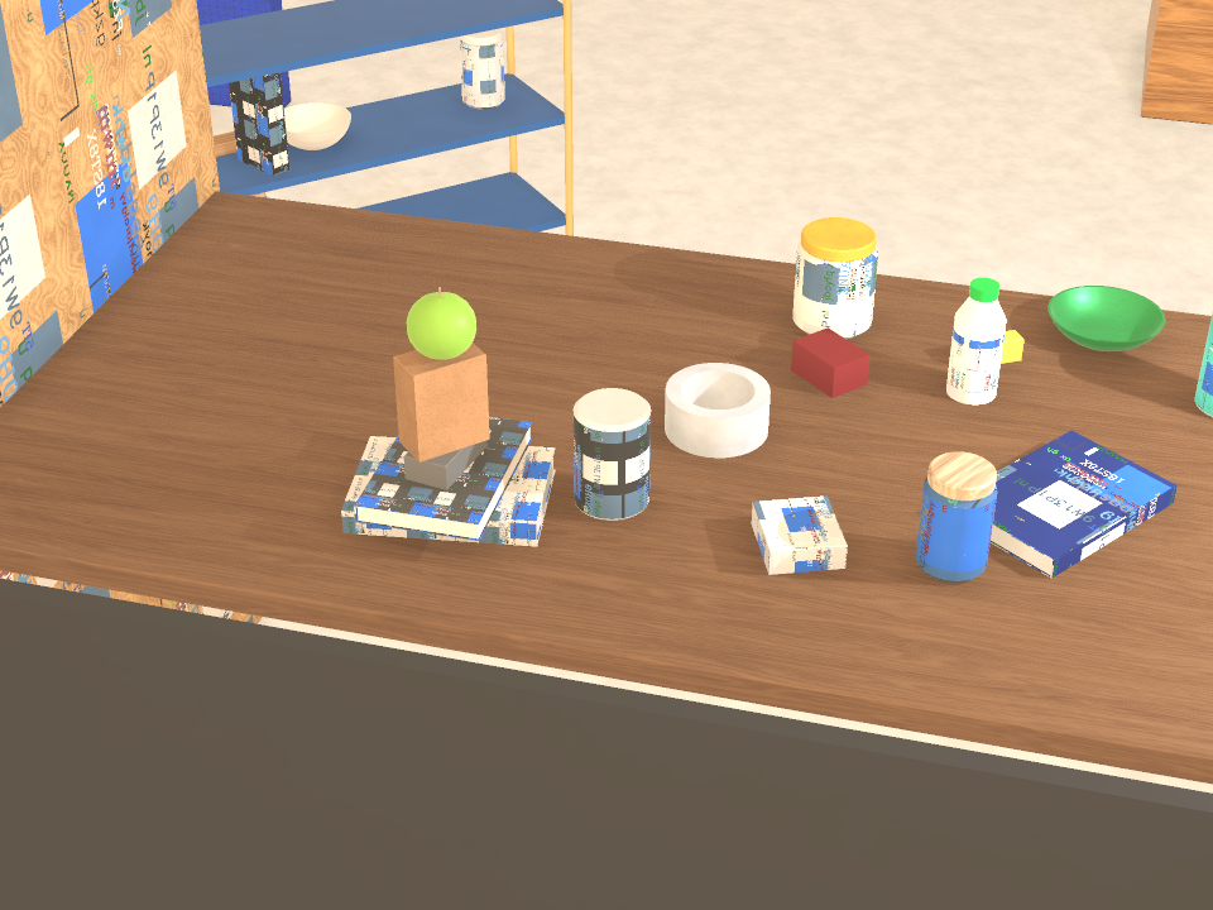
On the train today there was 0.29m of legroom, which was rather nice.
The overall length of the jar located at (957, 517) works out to 0.12m.
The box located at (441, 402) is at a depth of 1.74m.
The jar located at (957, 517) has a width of 0.07m.
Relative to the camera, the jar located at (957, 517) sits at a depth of 1.69m.
